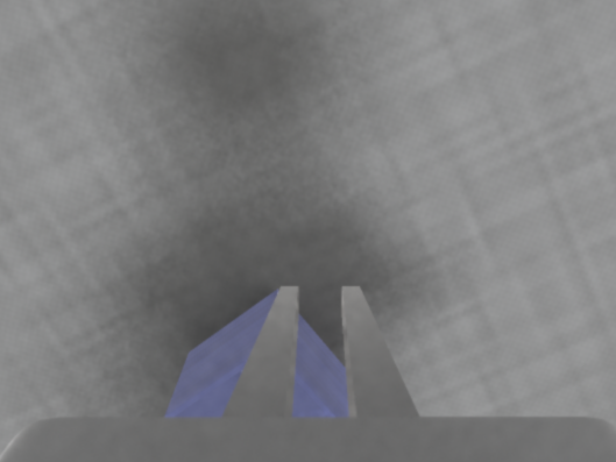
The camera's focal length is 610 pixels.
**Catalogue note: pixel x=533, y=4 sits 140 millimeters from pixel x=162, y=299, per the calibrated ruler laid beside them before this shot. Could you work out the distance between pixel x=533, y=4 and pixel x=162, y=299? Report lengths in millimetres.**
You said it's 140 millimeters.

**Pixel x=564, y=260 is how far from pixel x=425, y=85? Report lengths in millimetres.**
It comes to 70 millimeters.

